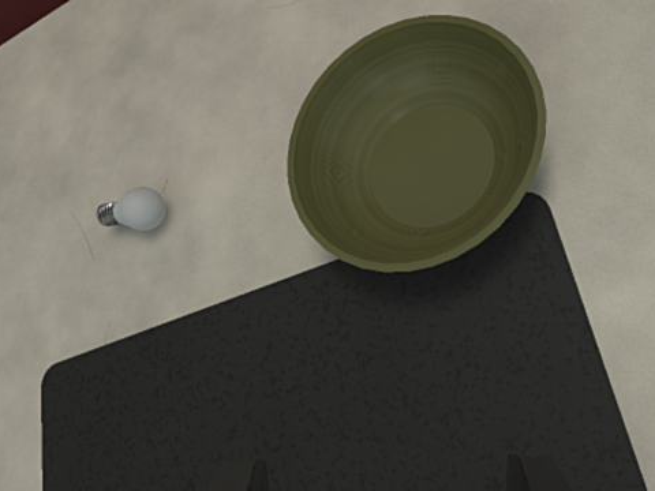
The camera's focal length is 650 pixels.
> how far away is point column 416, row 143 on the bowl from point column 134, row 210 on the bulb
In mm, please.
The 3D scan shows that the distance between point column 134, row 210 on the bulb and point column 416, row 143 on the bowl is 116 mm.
116mm
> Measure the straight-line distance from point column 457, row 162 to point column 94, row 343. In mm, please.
~167mm
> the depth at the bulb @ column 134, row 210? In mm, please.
~264mm
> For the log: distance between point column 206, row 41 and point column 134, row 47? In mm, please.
~44mm
